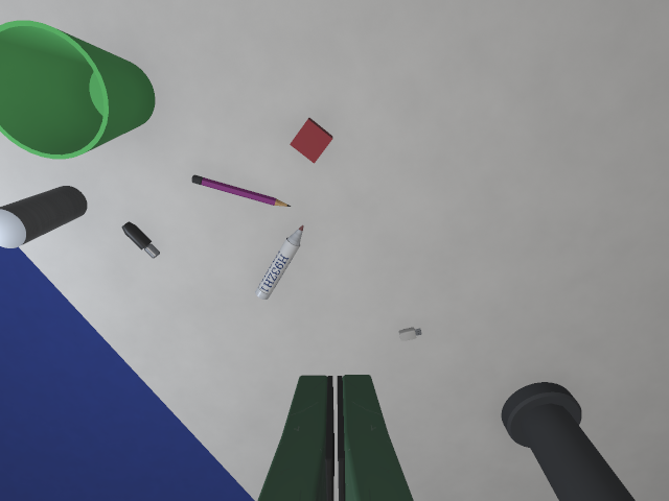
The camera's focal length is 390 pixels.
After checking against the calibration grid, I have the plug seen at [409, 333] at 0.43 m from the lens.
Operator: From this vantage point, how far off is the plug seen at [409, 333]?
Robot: 0.43 m, going by the figure you gave.
